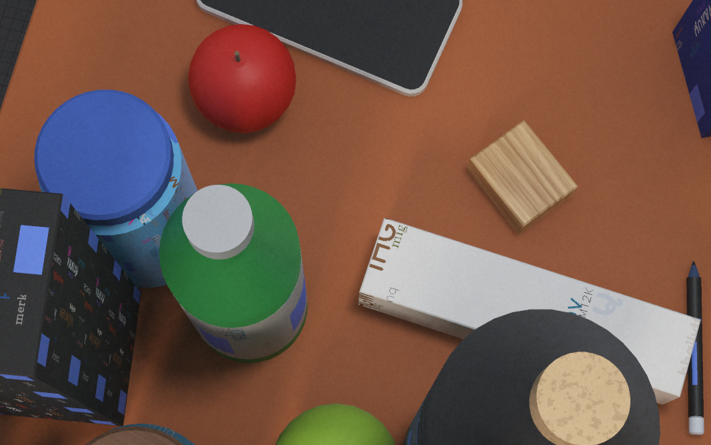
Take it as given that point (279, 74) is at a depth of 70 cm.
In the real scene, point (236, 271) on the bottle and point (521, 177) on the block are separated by 22.6 cm, point to point.
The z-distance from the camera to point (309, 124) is 74.4 cm.
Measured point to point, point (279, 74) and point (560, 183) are 17.2 cm apart.
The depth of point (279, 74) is 70 cm.
